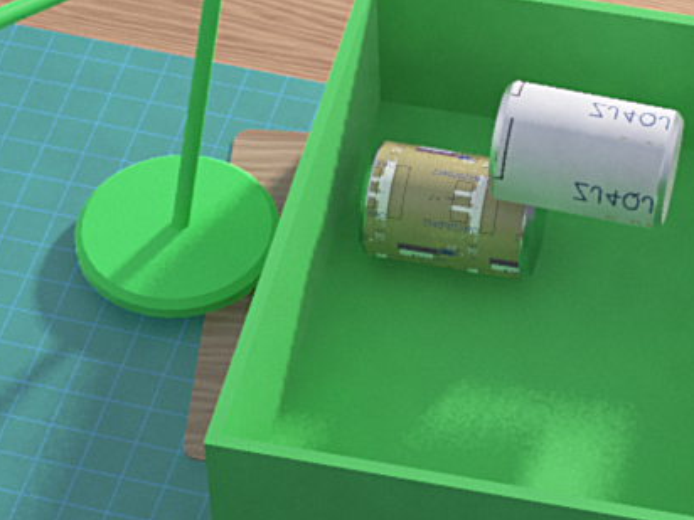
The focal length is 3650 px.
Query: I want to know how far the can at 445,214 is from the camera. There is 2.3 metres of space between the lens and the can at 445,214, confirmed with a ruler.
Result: 2.3 metres.
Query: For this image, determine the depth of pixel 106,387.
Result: 2.3 metres.
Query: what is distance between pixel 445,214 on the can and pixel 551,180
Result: 0.09 metres.
